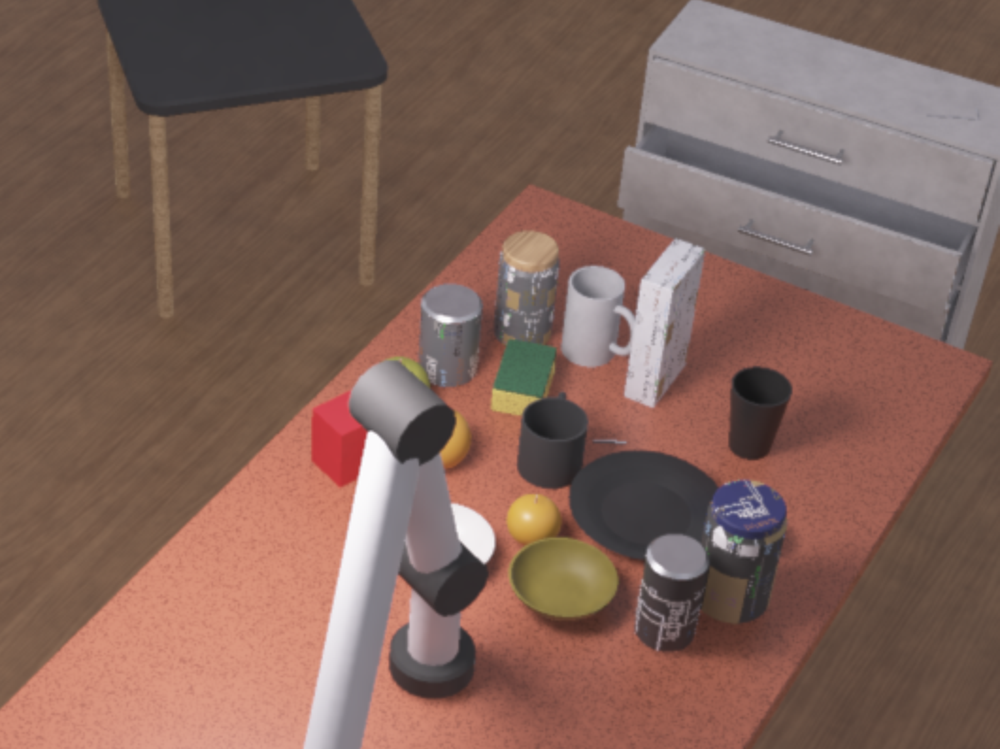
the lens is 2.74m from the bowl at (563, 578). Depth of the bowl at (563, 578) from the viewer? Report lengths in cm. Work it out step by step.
Distance = 274.0 cm, as given
There's nothing to calculate: the depth is 274.0 cm.
